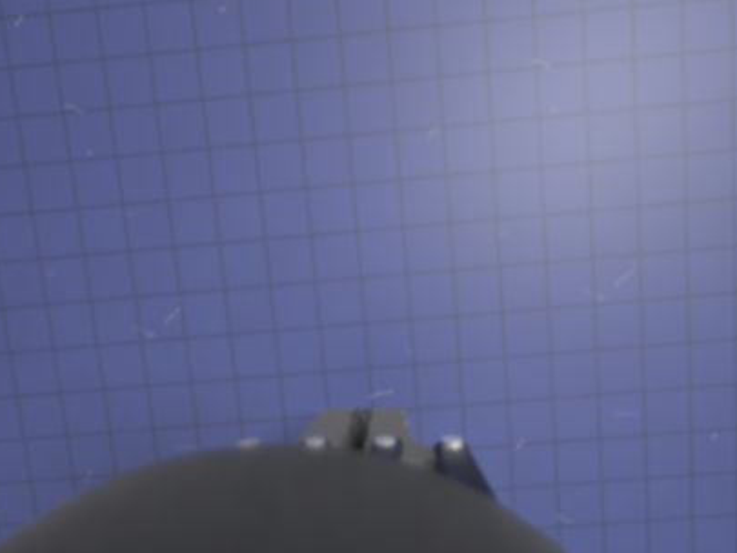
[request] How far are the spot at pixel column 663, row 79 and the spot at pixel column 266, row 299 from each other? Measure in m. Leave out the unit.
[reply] 0.166
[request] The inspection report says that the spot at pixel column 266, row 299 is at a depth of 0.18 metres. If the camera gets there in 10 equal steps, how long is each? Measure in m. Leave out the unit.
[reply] 0.018
